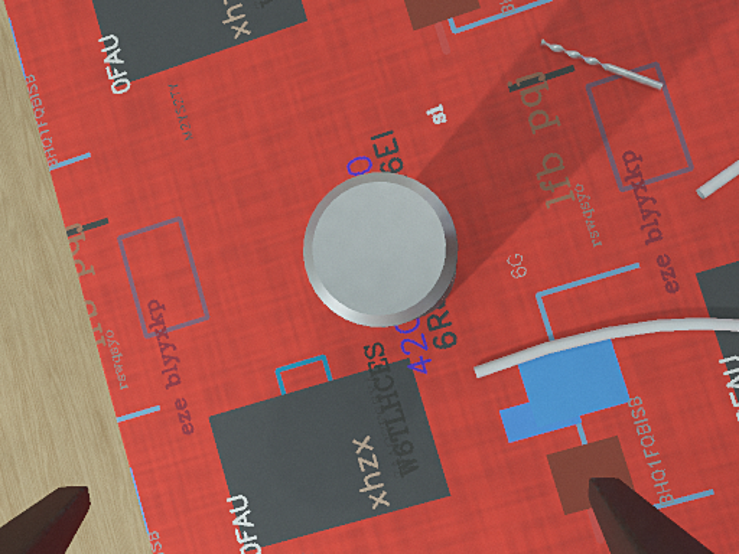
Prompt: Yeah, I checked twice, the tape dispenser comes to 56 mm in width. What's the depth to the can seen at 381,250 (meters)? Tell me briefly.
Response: Looks like 0.242 metres.

